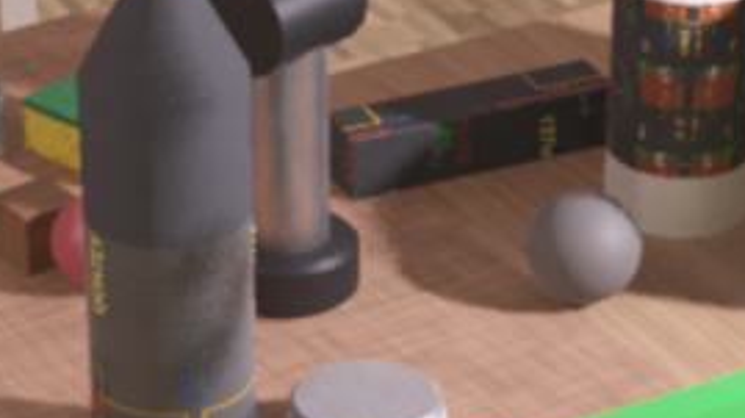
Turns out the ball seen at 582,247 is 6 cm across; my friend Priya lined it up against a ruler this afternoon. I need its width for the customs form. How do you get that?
Physical size = 6.0 cm (as stated)
There's nothing to calculate: the width is 6.0 cm.
